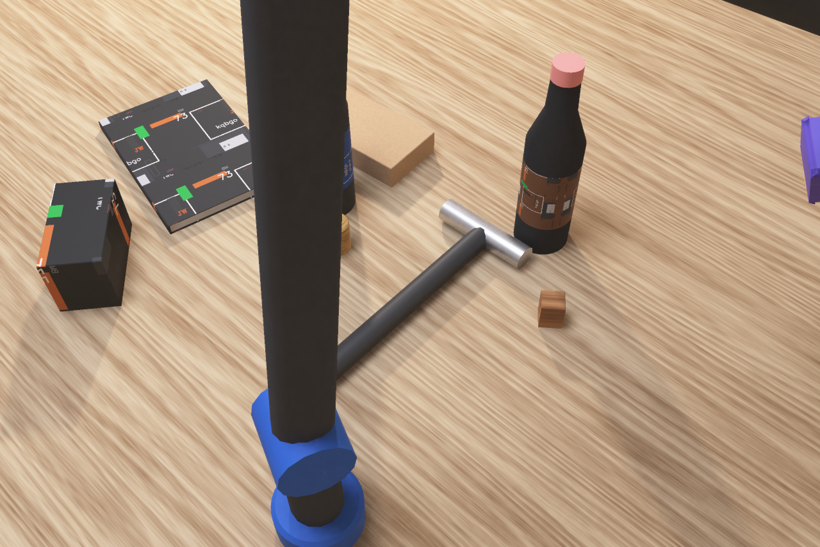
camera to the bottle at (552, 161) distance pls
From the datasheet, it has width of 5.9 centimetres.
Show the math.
True span ≈ 5.9 cm, as given
Edges: (524, 147), (583, 159)
Span in the image = √((583 - 524)² + (159 - 147)²) = 60 px
Focal length ≈ 840 px
Distance from the camera = focal length · true span / span in the image = 840 · 5.9 / 60 = 82.6 cm
